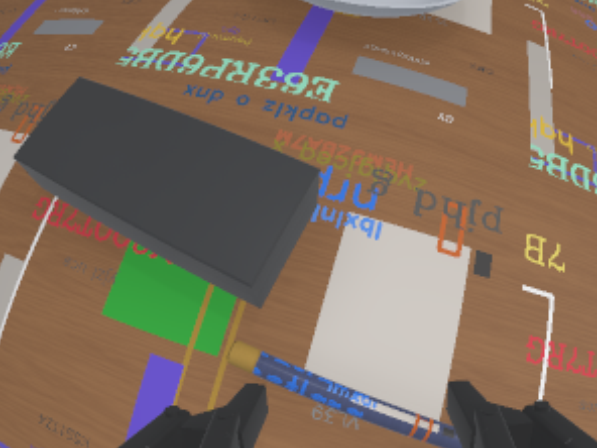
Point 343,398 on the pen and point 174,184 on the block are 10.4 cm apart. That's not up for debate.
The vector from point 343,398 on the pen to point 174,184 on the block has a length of 10.4 cm.
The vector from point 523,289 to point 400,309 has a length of 6.3 cm.
